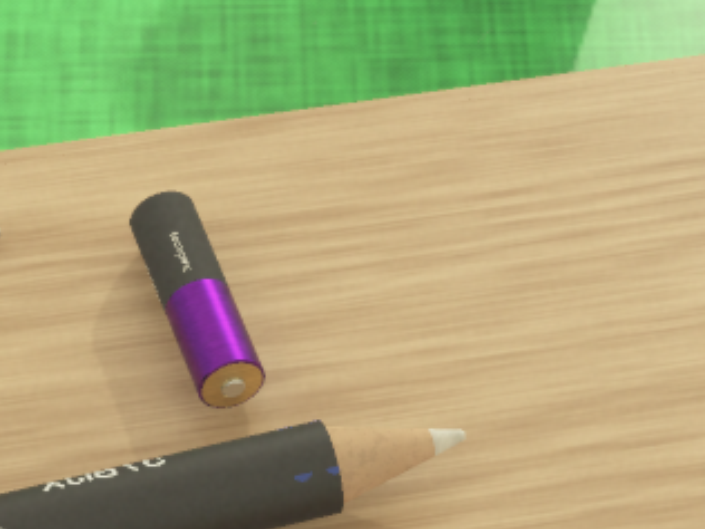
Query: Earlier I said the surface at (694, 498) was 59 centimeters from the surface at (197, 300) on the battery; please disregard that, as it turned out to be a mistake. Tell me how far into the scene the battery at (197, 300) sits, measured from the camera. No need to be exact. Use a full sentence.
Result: Seen from the camera, the battery at (197, 300) lies at a depth of 82 centimeters.
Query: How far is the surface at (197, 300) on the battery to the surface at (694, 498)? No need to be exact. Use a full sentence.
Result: The vector from the surface at (197, 300) on the battery to the surface at (694, 498) has a length of 11 centimeters.
